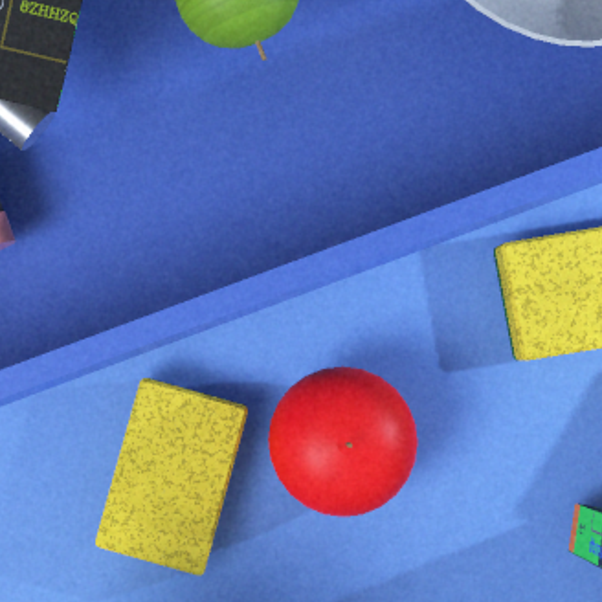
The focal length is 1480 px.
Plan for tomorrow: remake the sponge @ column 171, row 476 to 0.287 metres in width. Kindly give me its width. 0.061 metres
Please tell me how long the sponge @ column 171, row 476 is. 0.093 metres
